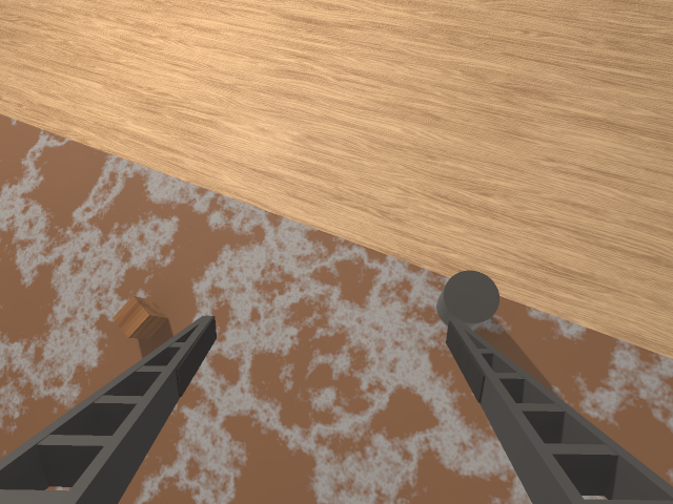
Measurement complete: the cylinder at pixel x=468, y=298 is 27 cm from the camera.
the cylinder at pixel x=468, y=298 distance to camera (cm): 27
